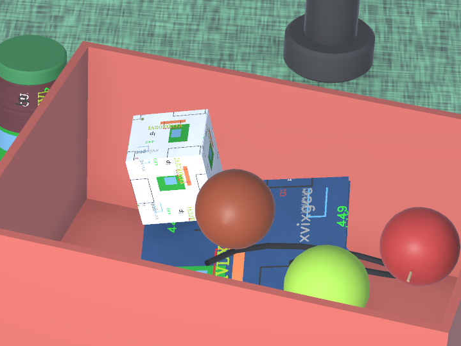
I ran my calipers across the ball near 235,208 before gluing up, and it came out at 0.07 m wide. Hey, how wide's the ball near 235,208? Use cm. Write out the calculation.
Physical size = 7.0 cm (from the question)
So the width is 7.0 cm.
